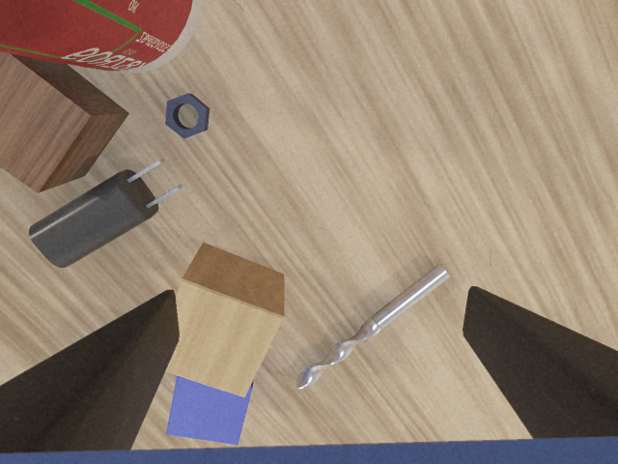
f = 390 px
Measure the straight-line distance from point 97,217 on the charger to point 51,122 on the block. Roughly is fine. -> 0.04 m.
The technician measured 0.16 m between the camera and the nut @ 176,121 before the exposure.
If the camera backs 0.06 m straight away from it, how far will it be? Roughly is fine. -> 0.22 m.
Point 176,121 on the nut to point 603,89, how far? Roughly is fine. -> 0.19 m.
